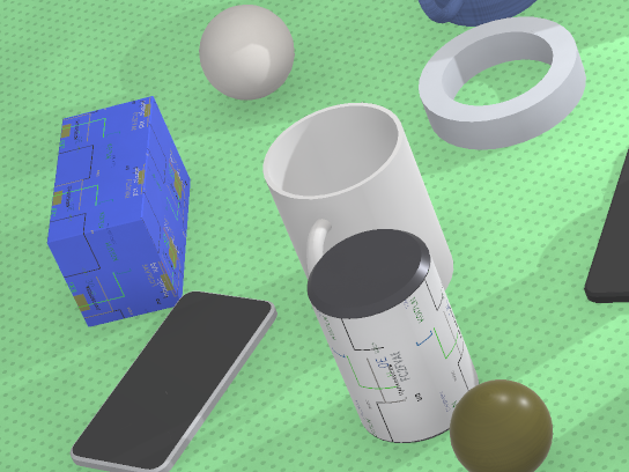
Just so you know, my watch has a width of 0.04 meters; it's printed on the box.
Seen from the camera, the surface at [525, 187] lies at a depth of 1.89 meters.
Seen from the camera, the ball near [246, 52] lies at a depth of 2.01 meters.
